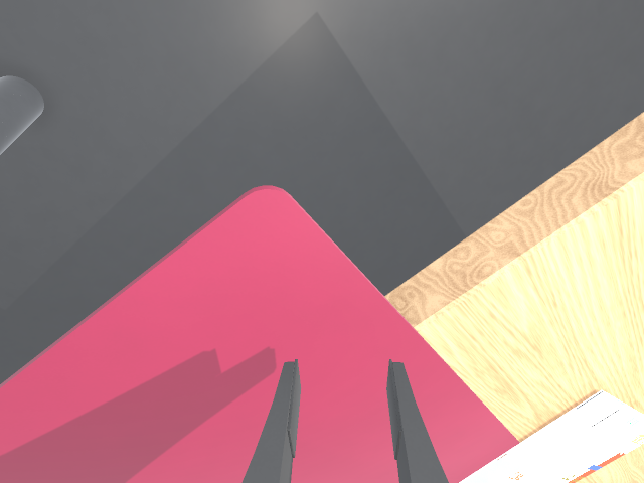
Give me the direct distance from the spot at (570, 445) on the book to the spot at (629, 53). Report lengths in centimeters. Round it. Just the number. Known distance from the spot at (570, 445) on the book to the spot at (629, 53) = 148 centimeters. 148
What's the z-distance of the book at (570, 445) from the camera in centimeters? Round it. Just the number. 31
